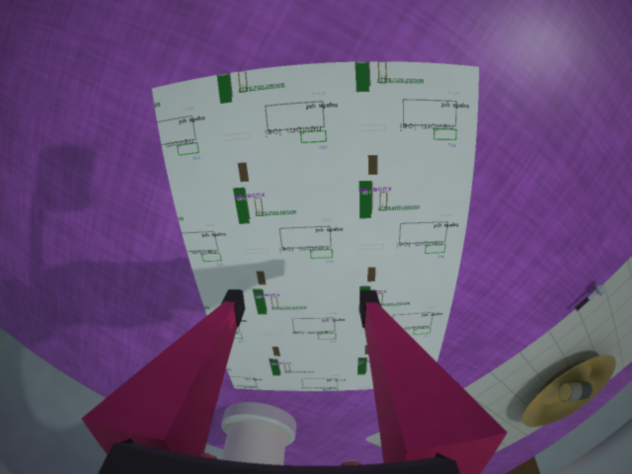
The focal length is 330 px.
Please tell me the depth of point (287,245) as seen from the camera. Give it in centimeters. ~23.2 cm.
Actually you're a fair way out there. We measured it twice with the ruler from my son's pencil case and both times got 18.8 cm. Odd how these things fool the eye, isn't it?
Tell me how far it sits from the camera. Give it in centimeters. 18.8 cm.
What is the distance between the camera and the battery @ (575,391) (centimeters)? ~23.6 cm.
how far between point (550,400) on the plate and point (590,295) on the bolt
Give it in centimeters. ~16.4 cm.
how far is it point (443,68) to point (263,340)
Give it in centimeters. ~20.8 cm.
